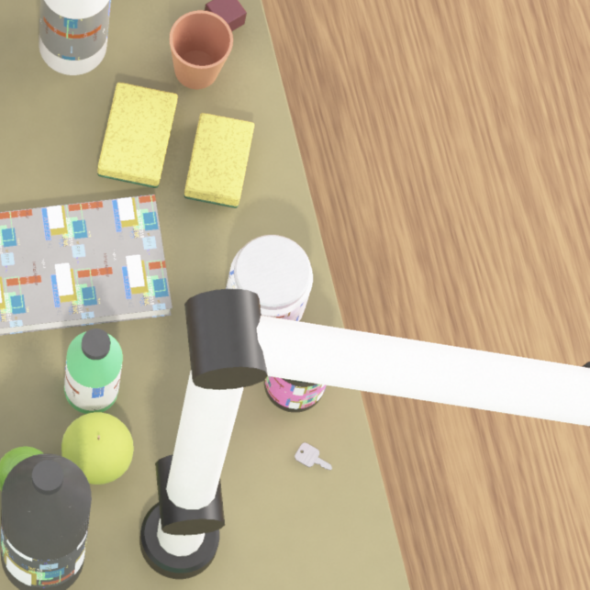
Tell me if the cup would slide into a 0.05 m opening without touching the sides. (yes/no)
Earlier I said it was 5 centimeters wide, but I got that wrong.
no
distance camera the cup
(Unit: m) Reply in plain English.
3.23 m, roughly.
